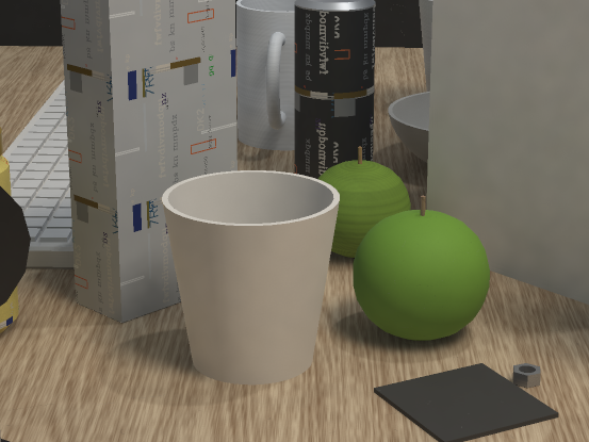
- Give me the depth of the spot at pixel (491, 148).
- Looks like 84.7 centimetres.
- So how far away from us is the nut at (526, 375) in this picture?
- That's 71.6 centimetres.
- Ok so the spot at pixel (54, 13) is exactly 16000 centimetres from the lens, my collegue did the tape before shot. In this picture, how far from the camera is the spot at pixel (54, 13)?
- It looks closer to 143.4 centimetres, so I'd double-check that 16000 centimetres.
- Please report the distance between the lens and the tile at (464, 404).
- The camera is 69.7 centimetres from the tile at (464, 404).
